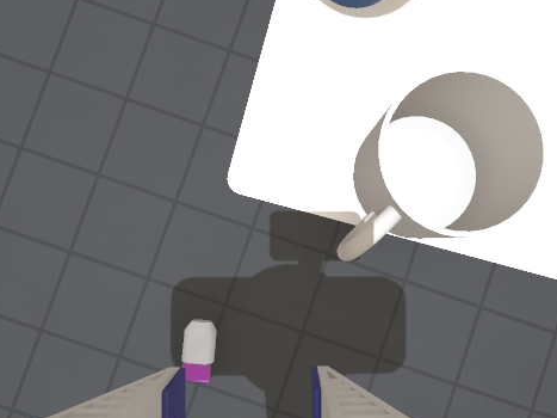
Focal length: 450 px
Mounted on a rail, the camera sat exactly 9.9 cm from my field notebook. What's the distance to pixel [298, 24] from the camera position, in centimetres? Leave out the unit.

31.6

